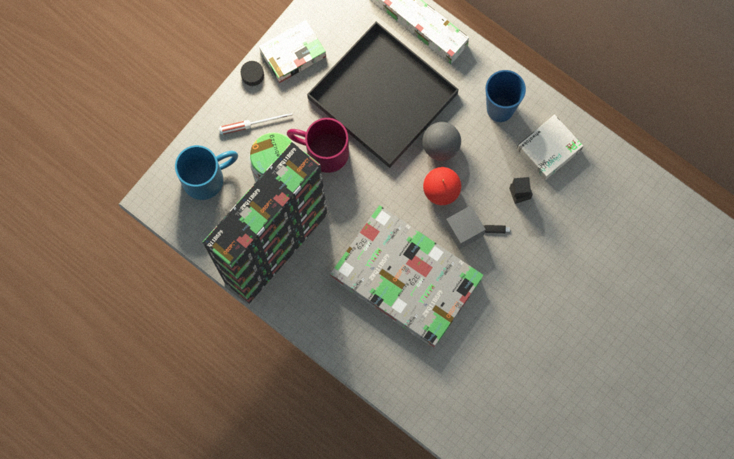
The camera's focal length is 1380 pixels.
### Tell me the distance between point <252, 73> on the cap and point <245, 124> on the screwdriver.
My estimate is 0.09 m.

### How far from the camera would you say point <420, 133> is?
Point <420, 133> sits about 2.41 m away.

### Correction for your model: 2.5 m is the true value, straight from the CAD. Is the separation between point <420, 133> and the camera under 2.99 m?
yes

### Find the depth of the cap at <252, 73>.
That's 2.51 m.

